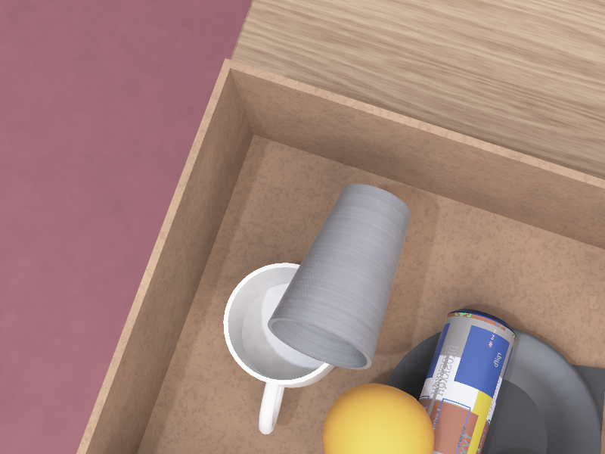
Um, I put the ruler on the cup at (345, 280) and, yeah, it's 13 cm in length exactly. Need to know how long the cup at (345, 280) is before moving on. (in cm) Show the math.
Actual span = 13.0 cm (your figure)
No estimate is needed, so the answer is 13.0 cm.
